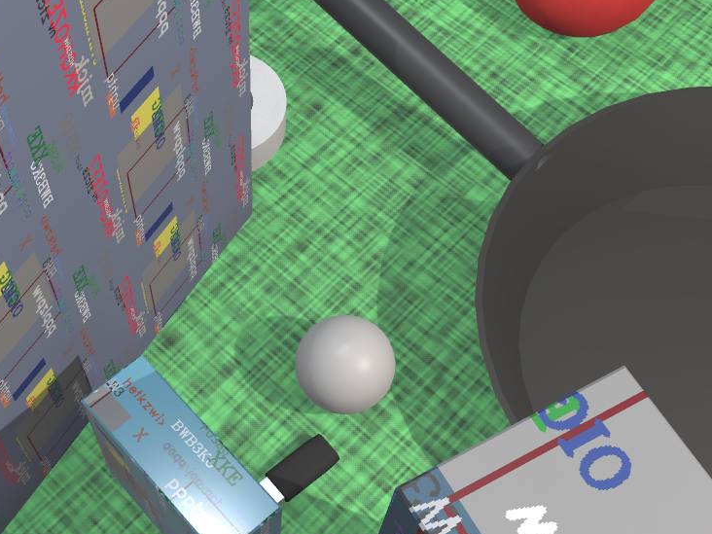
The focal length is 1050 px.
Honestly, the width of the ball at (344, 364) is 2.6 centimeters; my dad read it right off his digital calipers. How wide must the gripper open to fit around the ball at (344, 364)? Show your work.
True size ≈ 2.6 cm (as stated)
There's nothing to calculate: the width is 2.6 cm.
